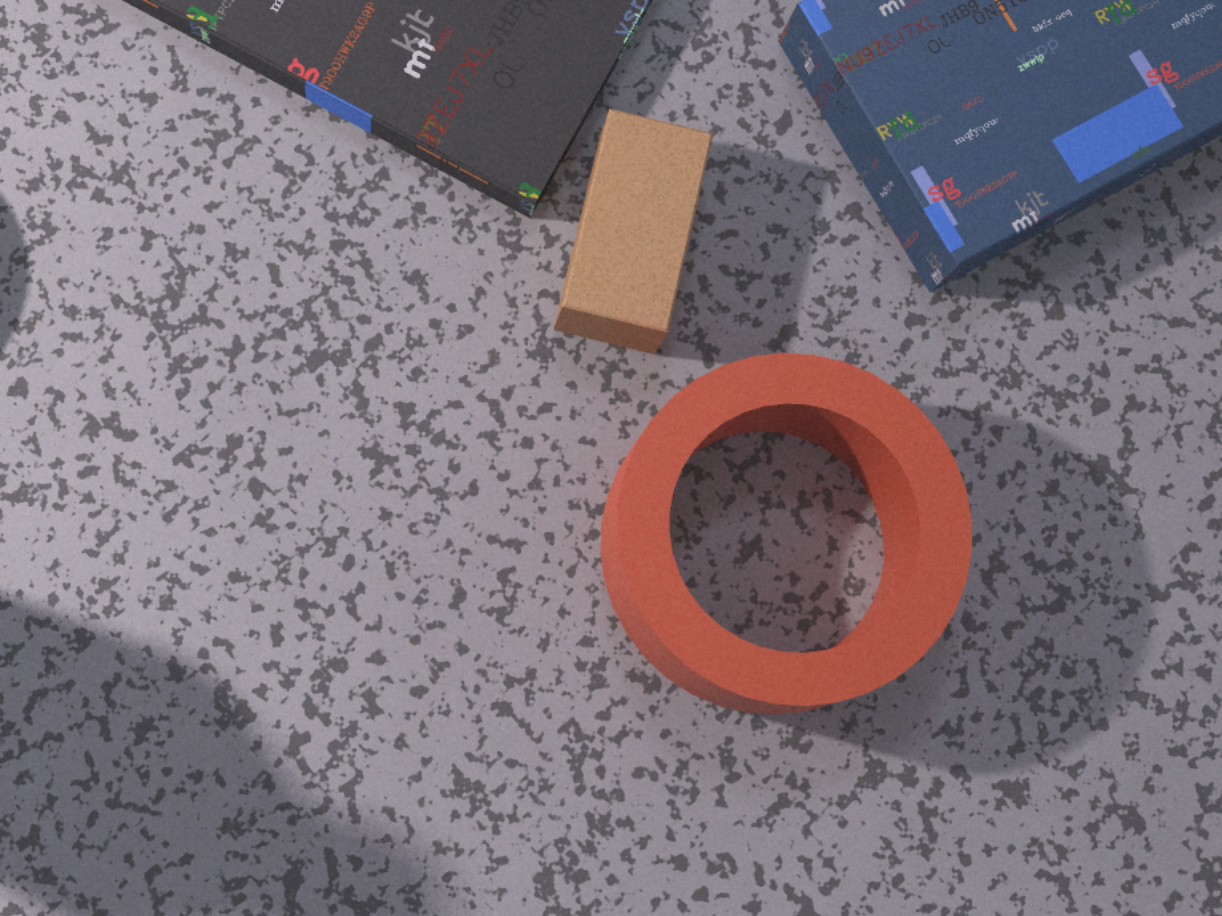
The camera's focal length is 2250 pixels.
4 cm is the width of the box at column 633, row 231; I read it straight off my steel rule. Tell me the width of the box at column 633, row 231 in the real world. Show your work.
Actual span: about 4.0 cm (given)
Answer: 4.0 cm
